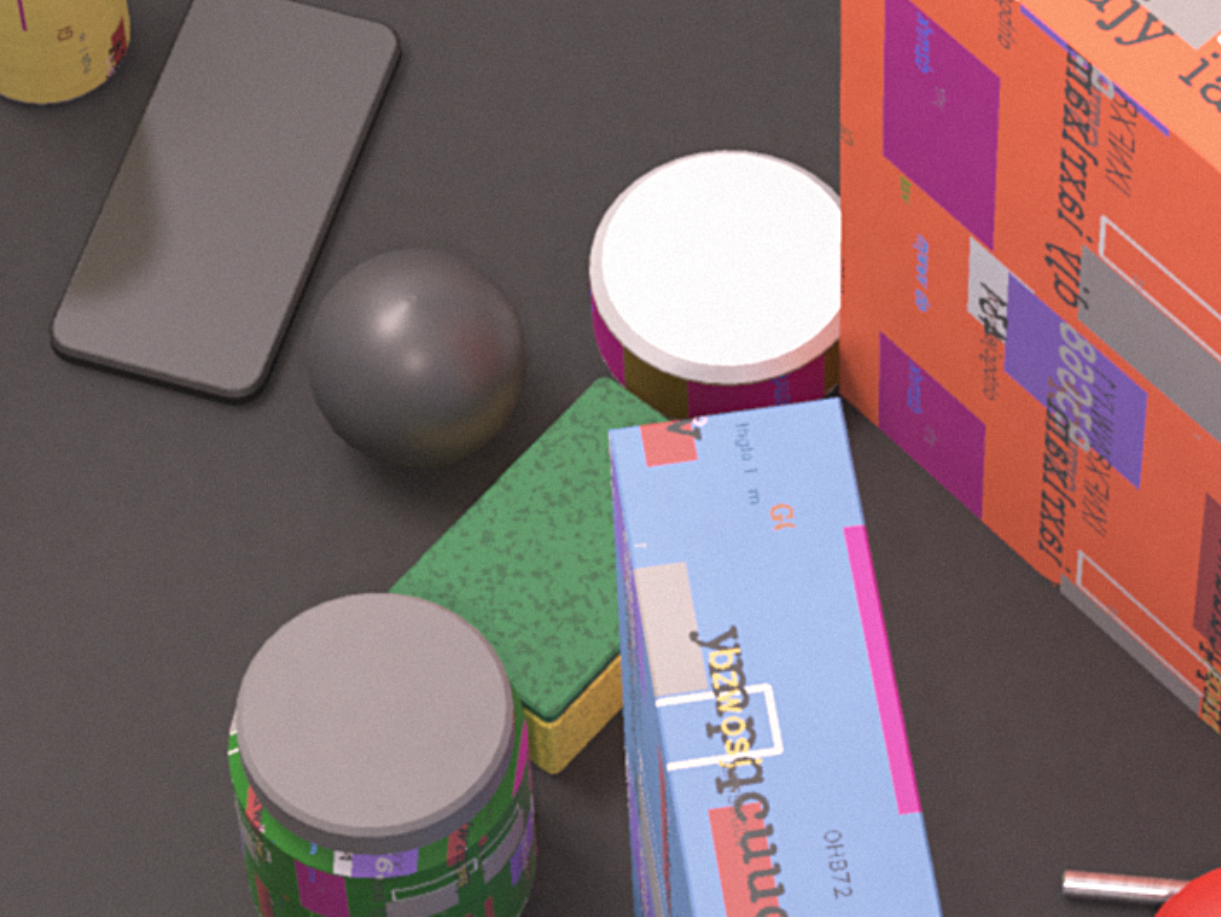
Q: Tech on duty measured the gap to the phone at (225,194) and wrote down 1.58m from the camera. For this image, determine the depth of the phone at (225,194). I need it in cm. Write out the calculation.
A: Distance = 158.0 cm (given)
No estimate is needed, so the answer is 158.0 cm.
